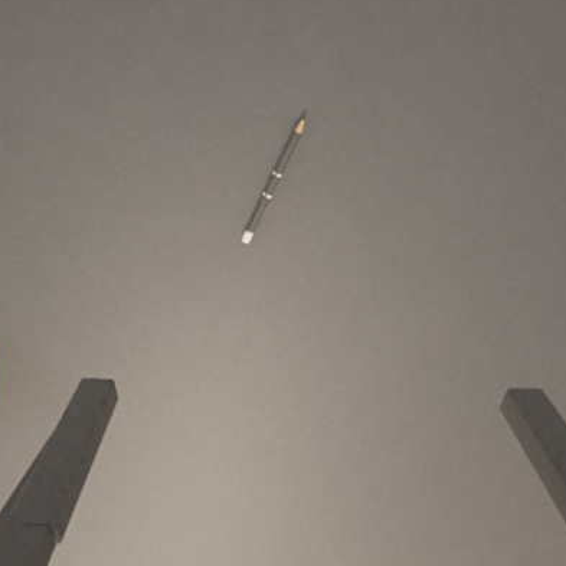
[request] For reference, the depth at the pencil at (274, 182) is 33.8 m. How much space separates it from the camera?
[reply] That 33.8 m doesn't fit this picture. I'd estimate 33.8 centimeters.
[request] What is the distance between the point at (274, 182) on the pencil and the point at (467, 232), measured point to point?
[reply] I'd say 16.7 centimeters.
